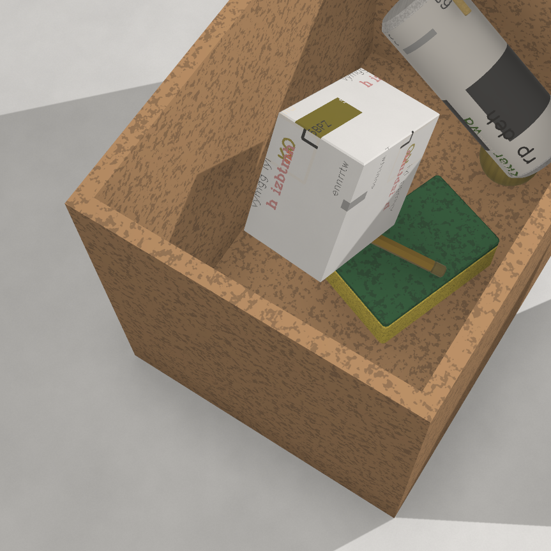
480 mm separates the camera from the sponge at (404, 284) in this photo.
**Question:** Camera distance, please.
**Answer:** 480 mm

